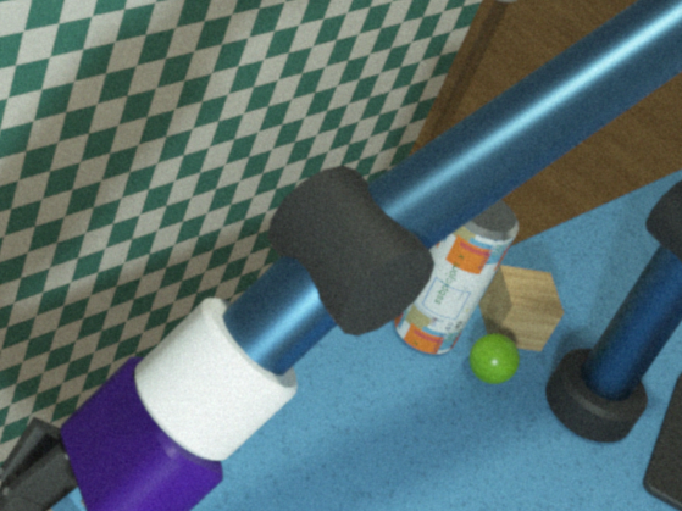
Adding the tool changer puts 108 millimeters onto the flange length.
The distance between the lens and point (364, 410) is 1125 millimeters.
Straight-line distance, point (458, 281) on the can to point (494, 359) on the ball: 74 millimeters.
